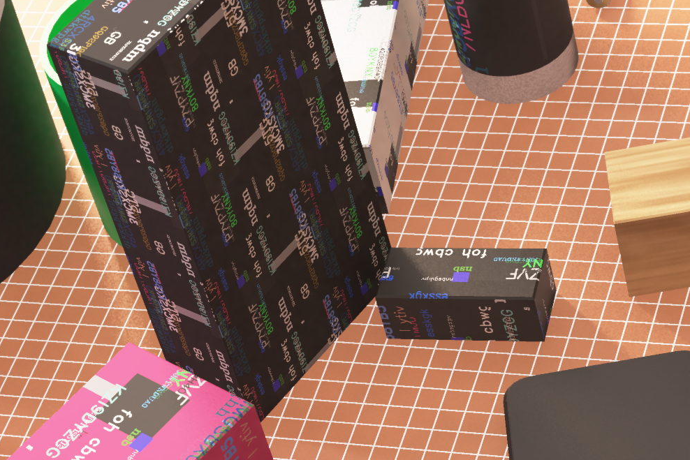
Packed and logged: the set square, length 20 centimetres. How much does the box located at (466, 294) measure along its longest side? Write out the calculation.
Distance from the camera ≈ 100.1 cm
Opposite edges: (376, 293), (554, 295)
Size in pixels = √((554 - 376)² + (295 - 293)²) = 178 px
Focal length ≈ 2700 px
Real size = distance from the camera × size in pixels / focal length = 100.1 × 178 / 2700 = 6.6 cm
